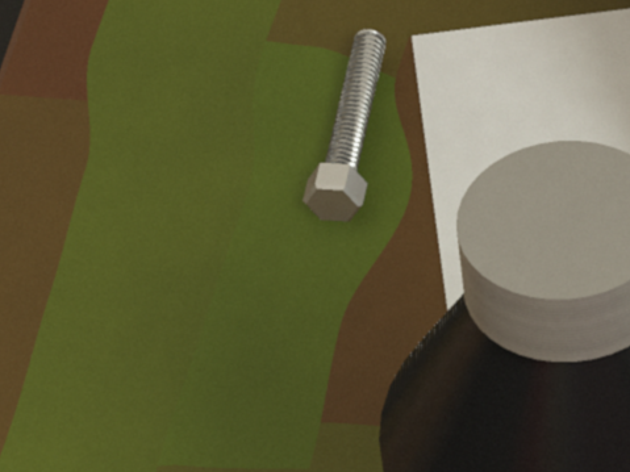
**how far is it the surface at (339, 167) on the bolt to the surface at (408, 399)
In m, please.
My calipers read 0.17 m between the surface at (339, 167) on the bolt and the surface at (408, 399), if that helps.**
0.17 m

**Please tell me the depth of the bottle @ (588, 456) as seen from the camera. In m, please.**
~0.7 m

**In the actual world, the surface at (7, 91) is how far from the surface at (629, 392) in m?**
~0.25 m

